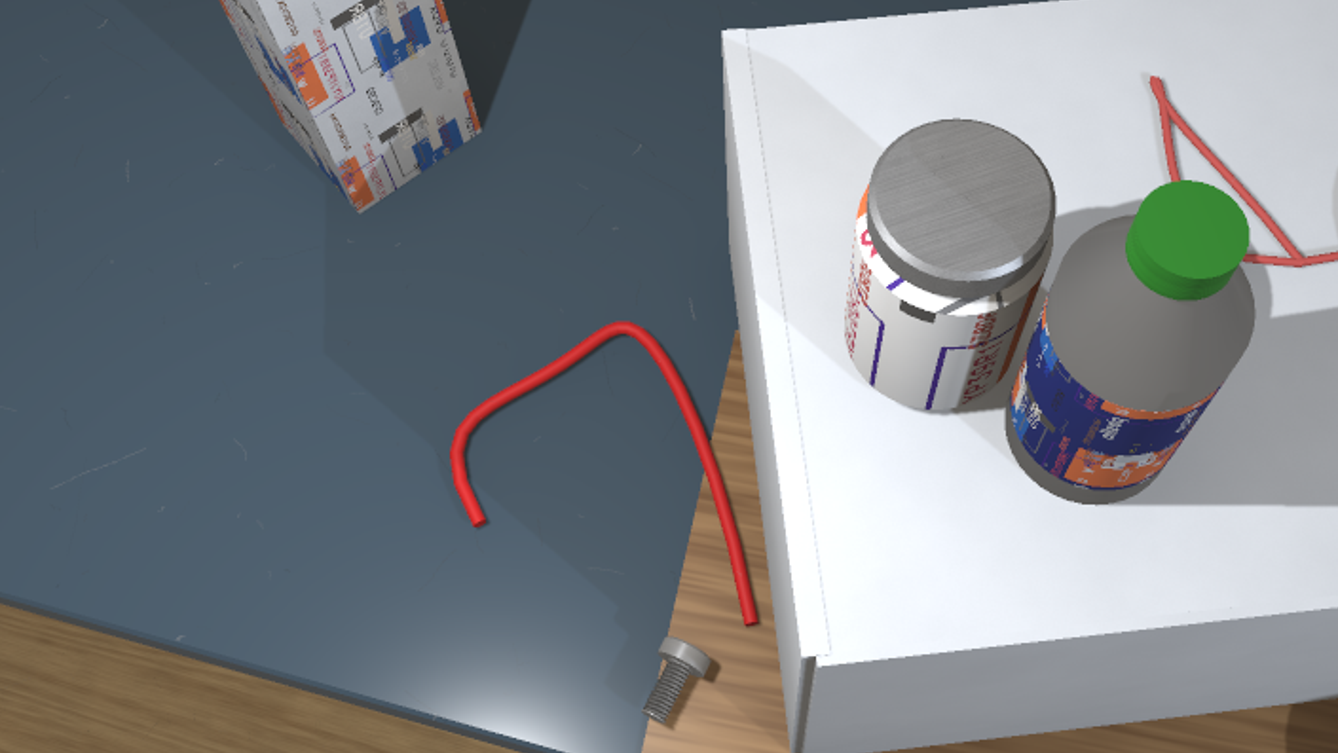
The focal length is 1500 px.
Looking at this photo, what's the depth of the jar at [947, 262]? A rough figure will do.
Approximately 0.44m.
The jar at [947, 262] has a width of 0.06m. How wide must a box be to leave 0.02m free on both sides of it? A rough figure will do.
0.1m.
